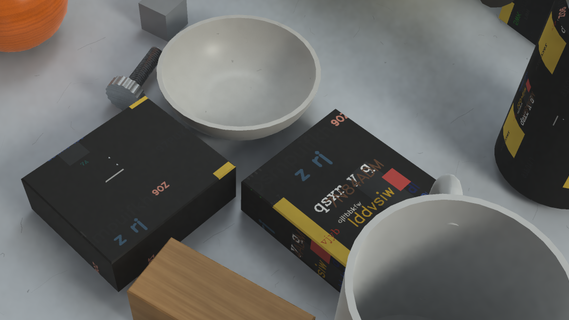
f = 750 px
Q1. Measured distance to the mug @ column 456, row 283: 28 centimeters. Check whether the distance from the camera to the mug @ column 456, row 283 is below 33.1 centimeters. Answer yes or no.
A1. Yes.

